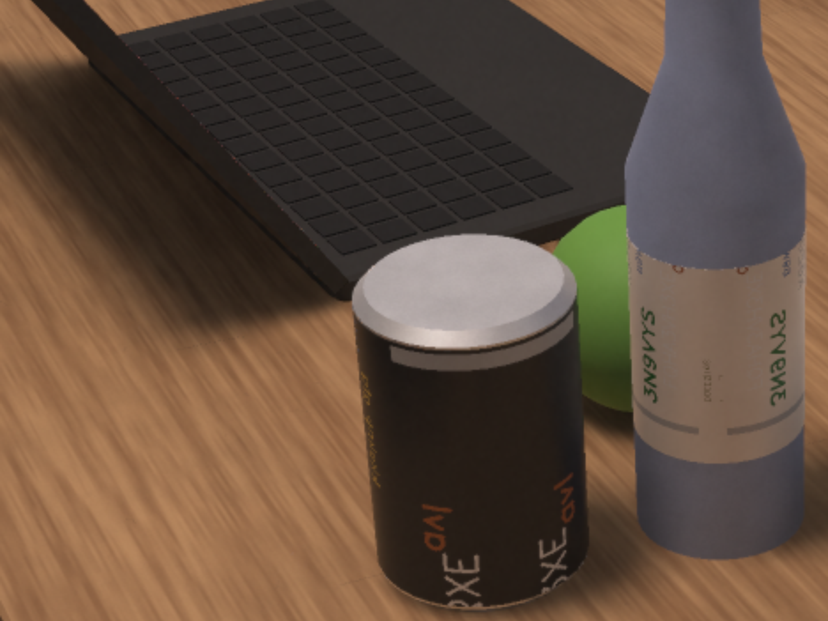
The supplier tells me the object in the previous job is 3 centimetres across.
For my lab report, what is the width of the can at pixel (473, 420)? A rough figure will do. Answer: 7 centimetres.
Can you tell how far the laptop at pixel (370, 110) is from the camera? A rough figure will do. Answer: 117 centimetres.
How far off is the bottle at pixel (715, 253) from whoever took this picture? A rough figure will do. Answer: 81 centimetres.
